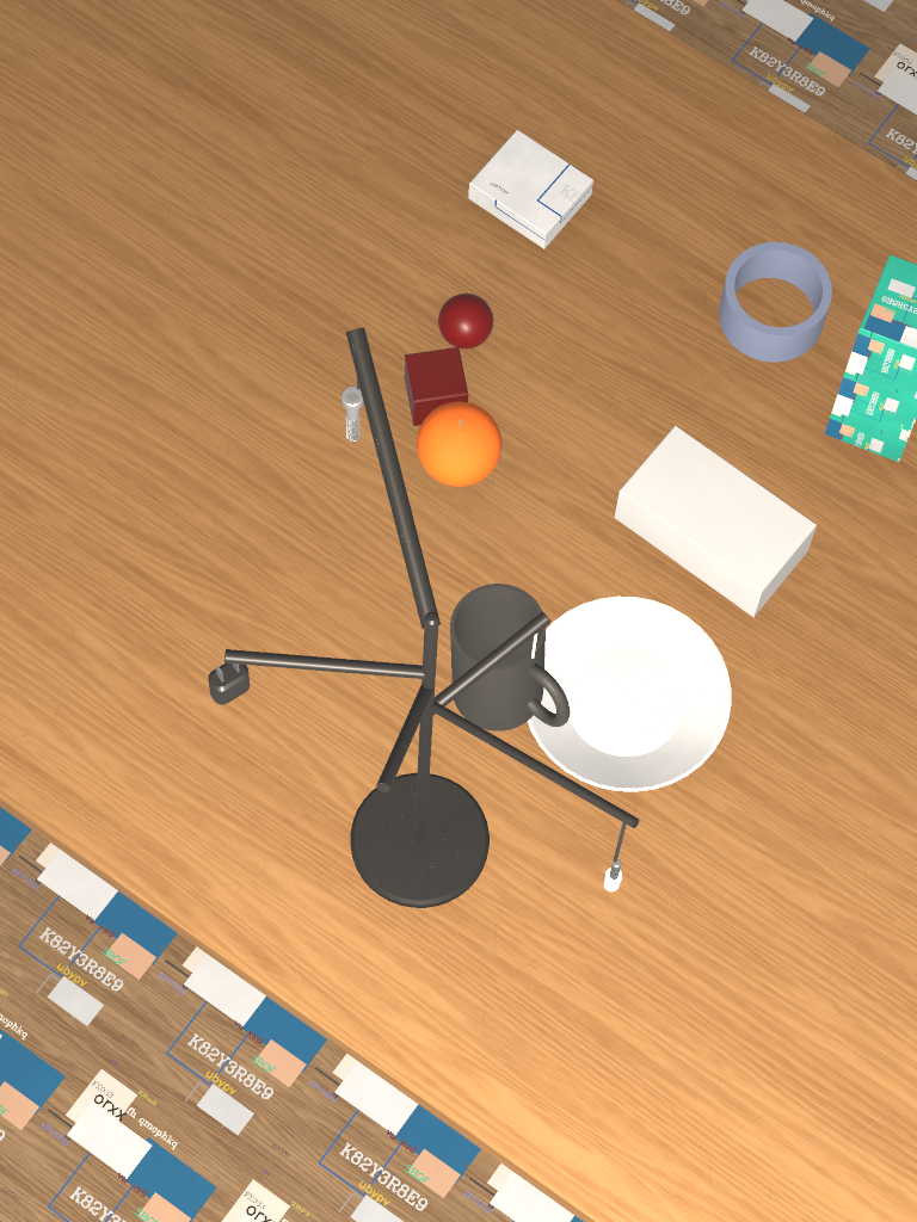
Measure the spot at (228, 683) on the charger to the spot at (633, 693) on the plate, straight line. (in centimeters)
49 cm.
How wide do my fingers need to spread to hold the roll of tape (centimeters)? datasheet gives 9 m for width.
About 9 cm, going by the photo. Is 9 m a typo?
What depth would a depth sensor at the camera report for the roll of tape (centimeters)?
248 cm.
